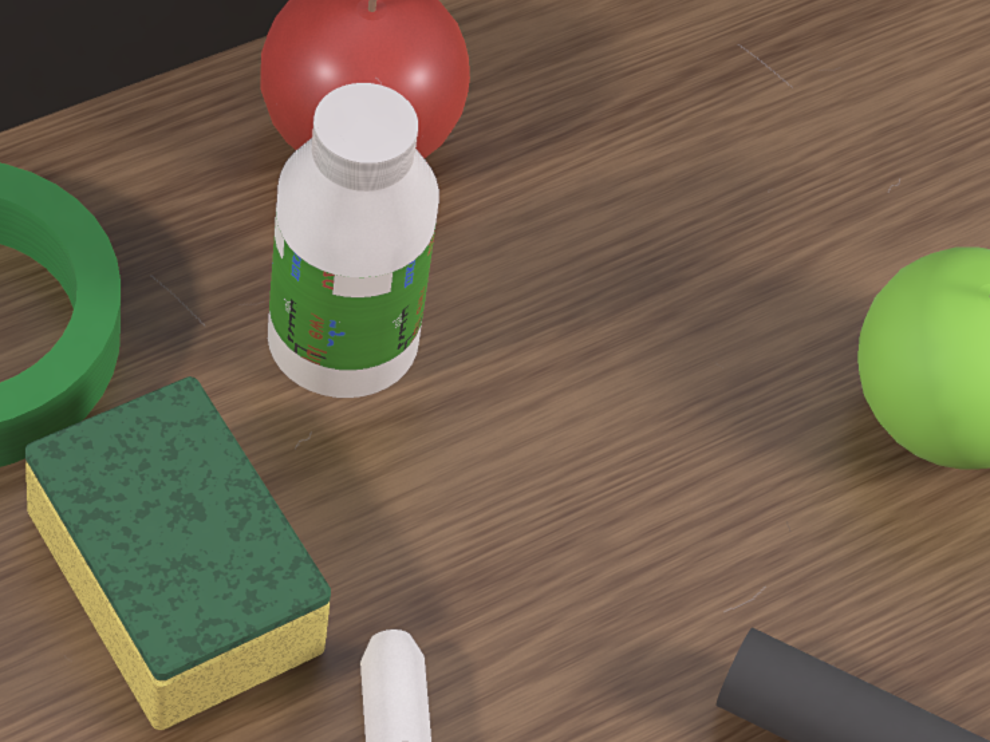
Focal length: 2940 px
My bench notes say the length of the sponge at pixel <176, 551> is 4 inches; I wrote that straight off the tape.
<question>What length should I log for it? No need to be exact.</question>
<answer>From what you told me, 4 inches.</answer>
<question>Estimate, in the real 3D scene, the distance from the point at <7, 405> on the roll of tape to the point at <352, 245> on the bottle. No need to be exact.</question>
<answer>It comes to 5 inches.</answer>
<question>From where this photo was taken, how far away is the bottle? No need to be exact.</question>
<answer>The depth is 38 inches.</answer>
